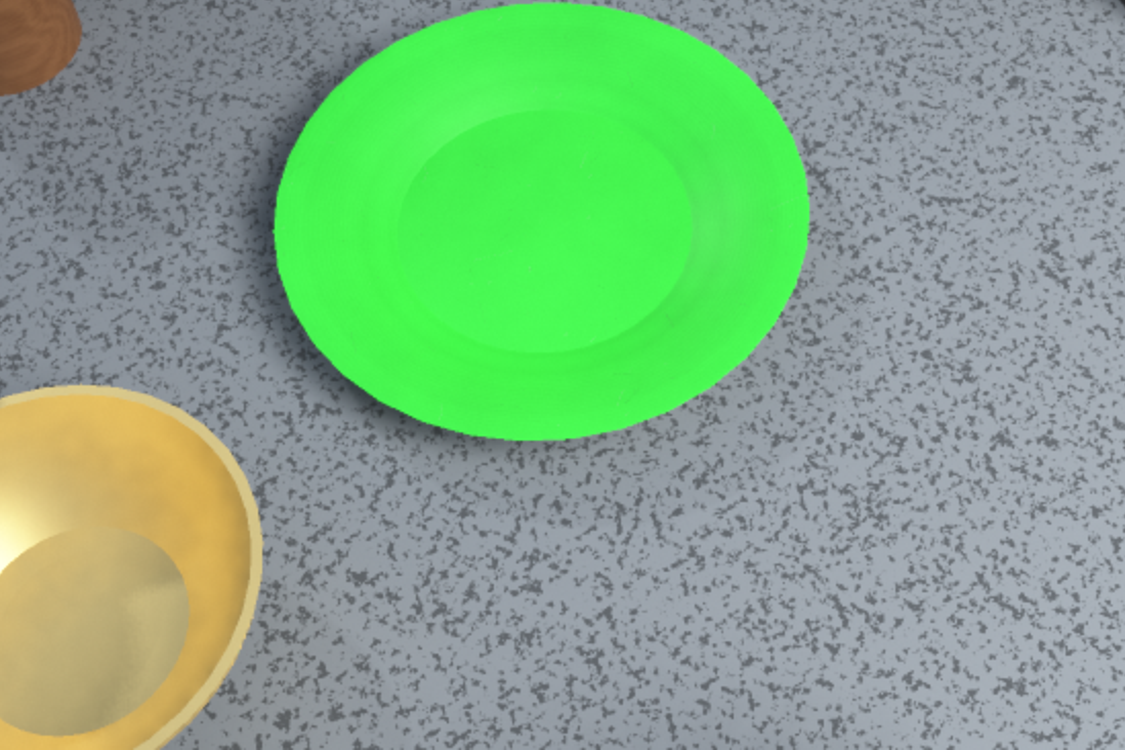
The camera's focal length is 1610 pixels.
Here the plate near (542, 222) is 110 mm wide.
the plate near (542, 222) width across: 110 mm
